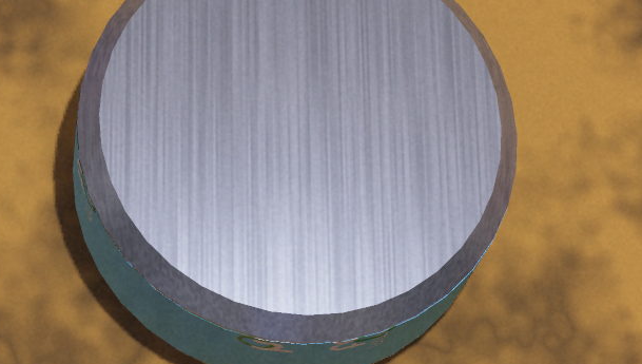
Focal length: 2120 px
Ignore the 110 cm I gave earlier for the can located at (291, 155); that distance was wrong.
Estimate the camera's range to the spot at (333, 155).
Maybe 40.1 cm.
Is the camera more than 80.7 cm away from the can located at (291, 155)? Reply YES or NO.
NO
